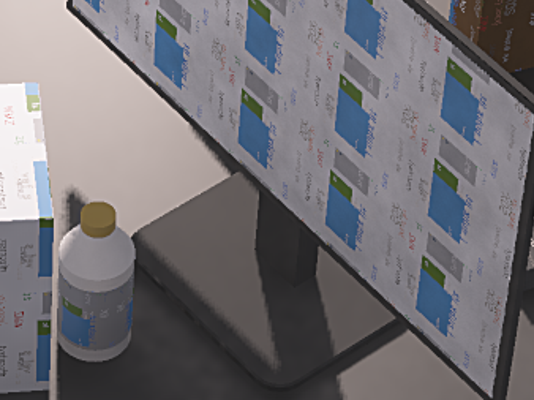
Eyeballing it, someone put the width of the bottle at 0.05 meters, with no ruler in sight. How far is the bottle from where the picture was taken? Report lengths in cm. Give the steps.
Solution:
True span: about 6.3 cm
Opposite edges: (59, 280), (133, 282)
Span in pixels = sqrt((133 - 59)^2 + (282 - 280)^2) = 74 px
Focal length: about 3750 px
Depth = focal length * true span / span in pixels = 3750 * 6.3 / 74 = 319.3 cm
